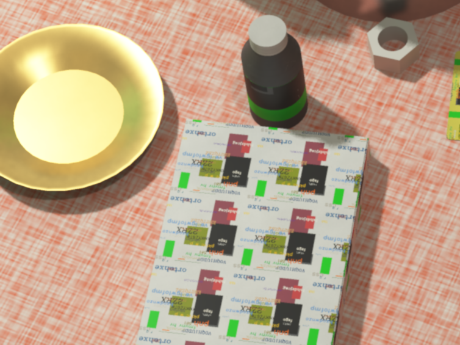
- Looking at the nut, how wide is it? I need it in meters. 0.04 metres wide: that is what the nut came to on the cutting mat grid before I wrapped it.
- 0.04 metres
